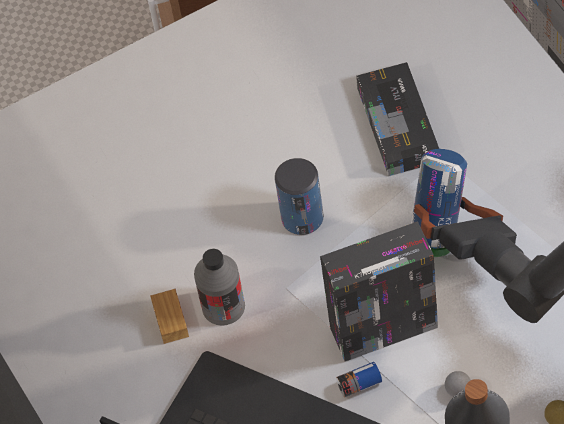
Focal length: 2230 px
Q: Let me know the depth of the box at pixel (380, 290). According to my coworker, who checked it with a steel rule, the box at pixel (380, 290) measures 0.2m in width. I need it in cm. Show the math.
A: Physical size = 20.0 cm (given)
Endpoints: (328, 310), (434, 272)
Size in pixels = √((434 - 328)² + (310 - 272)²) = 113 px
Distance from the camera = focal length × physical size / size in pixels = 2230 × 20.0 / 113 = 394.7 cm
